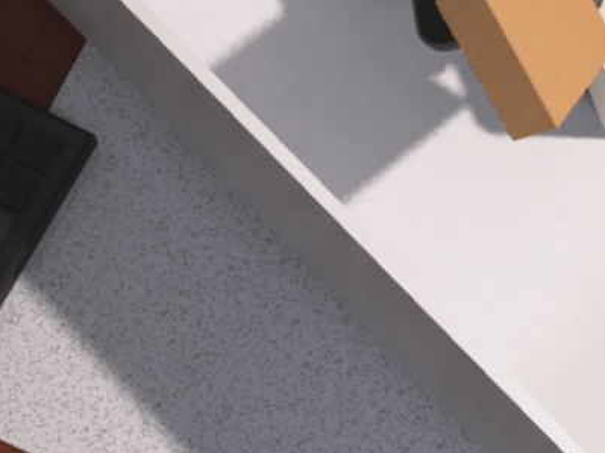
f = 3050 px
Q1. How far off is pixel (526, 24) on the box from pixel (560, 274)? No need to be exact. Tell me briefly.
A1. Around 0.13 m.

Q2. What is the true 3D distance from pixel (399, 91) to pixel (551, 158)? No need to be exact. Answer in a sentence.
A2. It comes to 0.07 m.

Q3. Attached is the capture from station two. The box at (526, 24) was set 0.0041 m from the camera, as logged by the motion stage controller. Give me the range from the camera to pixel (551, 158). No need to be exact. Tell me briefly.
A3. 1.26 m or so.

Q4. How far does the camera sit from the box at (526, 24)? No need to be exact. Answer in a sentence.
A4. Roughly 1.15 m. The 0.0041 m figure must have the wrong number or unit.

